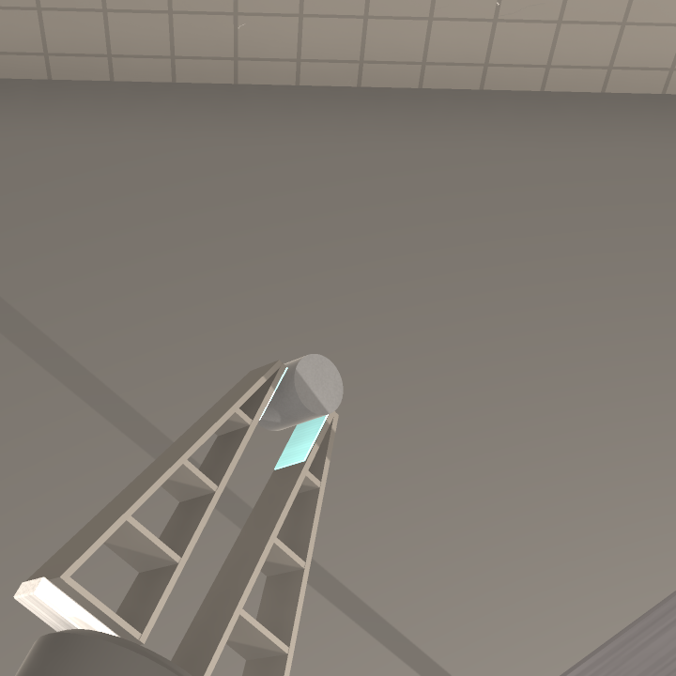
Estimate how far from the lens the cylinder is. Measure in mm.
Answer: Depth: 497 mm.
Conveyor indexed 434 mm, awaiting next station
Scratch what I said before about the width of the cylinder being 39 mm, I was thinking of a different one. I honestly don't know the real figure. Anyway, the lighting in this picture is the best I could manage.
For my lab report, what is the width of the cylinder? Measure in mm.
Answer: 25 mm or so.
